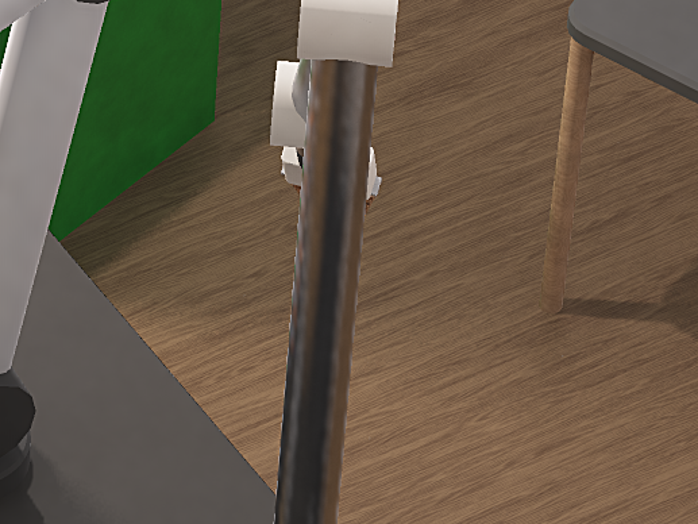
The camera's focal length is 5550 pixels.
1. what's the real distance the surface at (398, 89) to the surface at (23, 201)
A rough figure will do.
1.8 m
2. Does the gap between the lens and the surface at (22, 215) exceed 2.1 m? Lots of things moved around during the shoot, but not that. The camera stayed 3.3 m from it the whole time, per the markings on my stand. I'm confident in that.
yes
